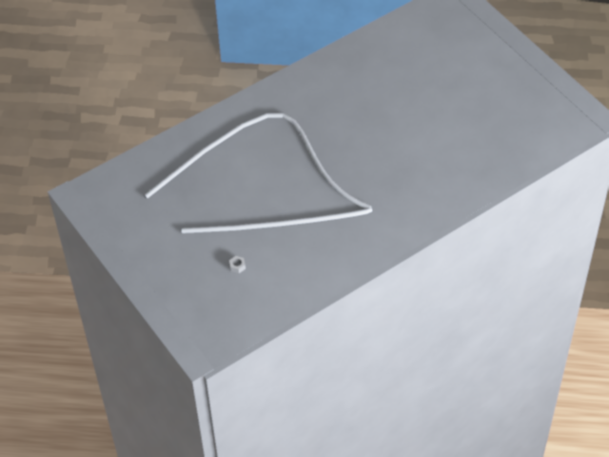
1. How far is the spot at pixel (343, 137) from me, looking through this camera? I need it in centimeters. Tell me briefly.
I'd say 102.1cm.
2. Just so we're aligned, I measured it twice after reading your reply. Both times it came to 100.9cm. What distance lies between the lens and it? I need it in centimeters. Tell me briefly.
100.9cm from the camera.
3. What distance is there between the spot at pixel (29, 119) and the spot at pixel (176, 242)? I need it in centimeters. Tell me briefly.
187.2cm
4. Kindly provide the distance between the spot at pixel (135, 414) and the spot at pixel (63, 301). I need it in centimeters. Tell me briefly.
58.4cm
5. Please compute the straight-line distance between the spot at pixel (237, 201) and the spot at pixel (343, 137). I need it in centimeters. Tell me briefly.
It comes to 9.2cm.
